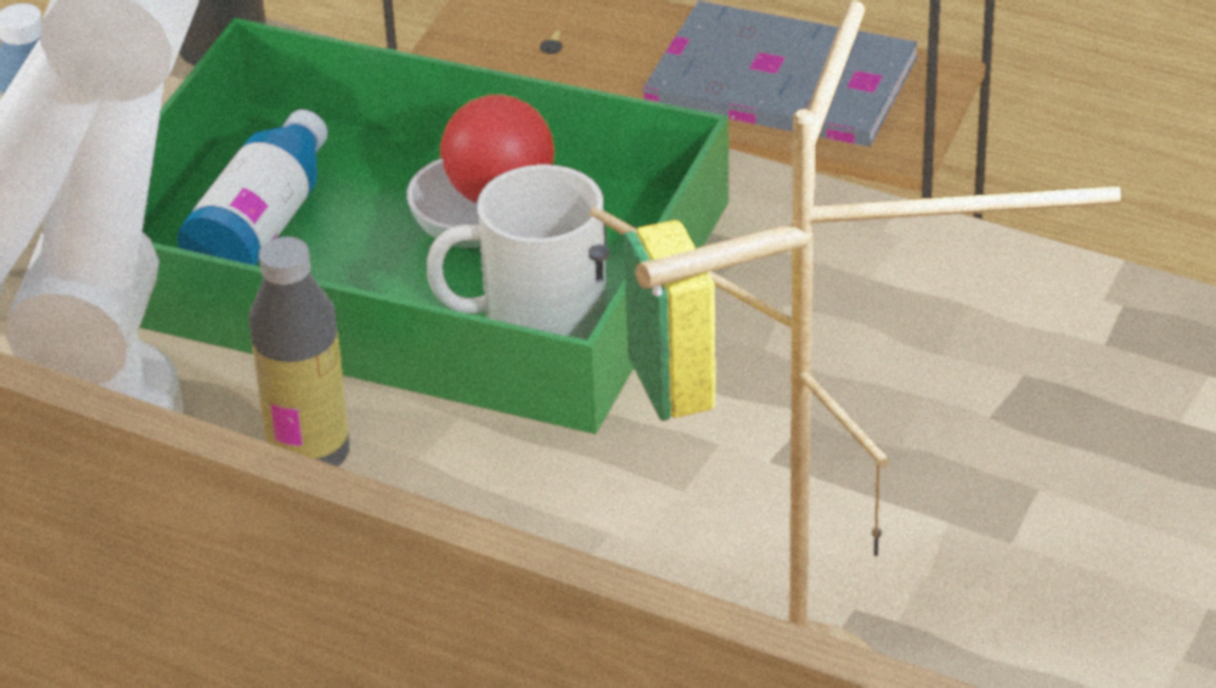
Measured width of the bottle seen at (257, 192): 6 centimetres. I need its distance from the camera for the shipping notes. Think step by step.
Real size ~ 6.0 cm (as stated)
Opposite edges: (229, 167), (292, 215)
Size in pixels = sqrt((292 - 229)**2 + (215 - 167)**2) = 79 px
Focal length ~ 3110 px
Distance = focal length * real size / size in pixels = 3110 * 6.0 / 79 = 236.2 cm
